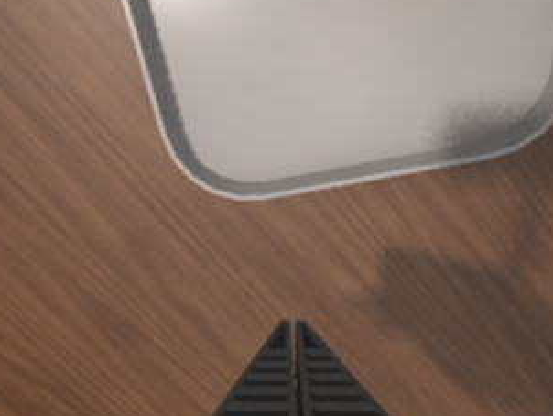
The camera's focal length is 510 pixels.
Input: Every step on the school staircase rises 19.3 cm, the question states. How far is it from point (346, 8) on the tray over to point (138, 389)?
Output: About 34 cm apart.
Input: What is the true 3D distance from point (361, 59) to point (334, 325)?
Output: They're about 20.1 cm apart.
